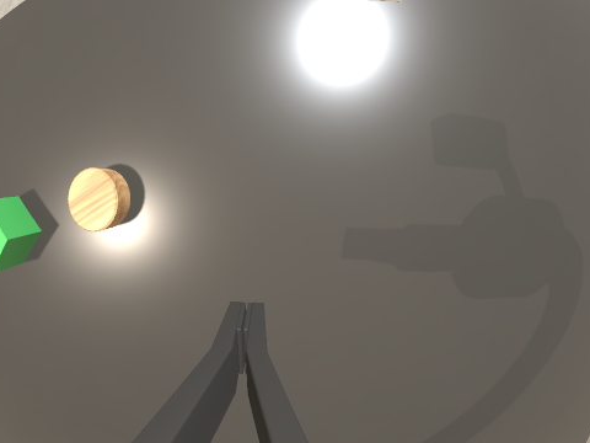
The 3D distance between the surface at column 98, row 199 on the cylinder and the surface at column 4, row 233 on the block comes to 88 mm.
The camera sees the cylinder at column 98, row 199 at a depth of 171 mm.
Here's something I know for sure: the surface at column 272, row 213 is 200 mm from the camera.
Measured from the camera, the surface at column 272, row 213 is 200 mm away.
